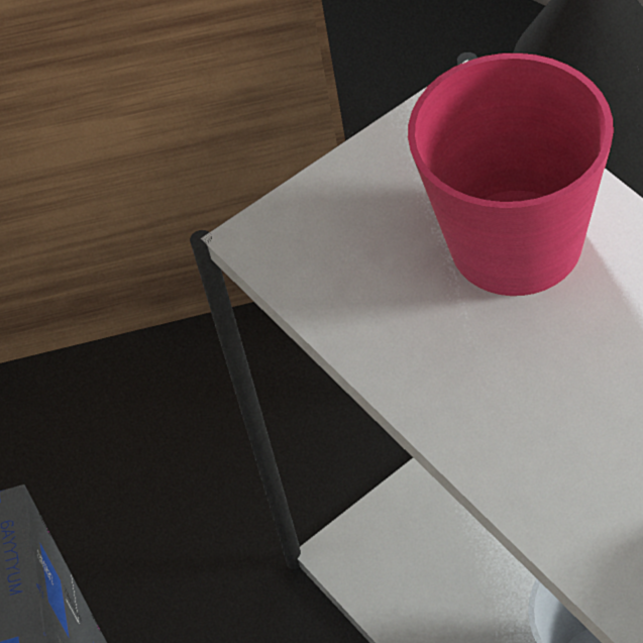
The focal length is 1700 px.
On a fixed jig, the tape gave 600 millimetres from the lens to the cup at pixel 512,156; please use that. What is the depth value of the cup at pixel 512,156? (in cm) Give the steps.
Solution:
Depth ≈ 60.0 cm (given)
So the depth is 60.0 cm.
